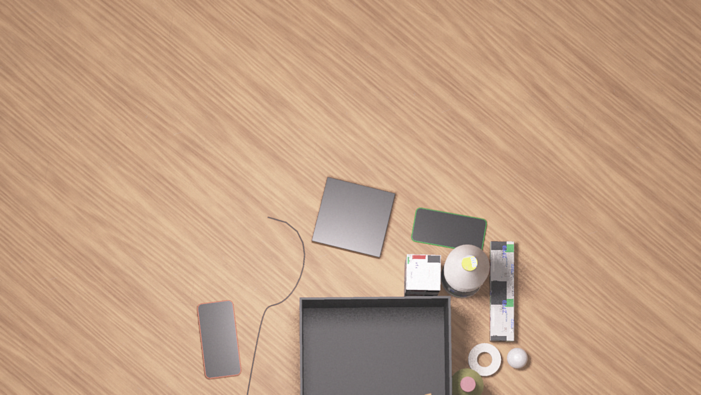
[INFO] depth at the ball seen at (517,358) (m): 5.3
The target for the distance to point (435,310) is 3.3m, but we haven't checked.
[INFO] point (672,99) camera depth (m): 5.4
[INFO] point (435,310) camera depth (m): 5.3
